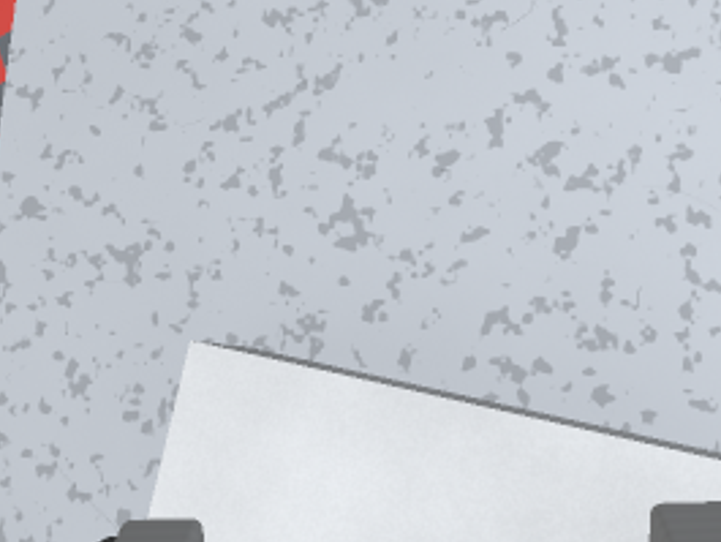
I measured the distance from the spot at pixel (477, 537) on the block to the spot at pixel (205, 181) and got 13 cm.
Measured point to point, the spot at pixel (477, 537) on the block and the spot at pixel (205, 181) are 13 cm apart.
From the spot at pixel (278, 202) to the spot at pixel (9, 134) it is 9 cm.
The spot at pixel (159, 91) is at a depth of 34 cm.
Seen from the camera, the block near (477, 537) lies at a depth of 26 cm.
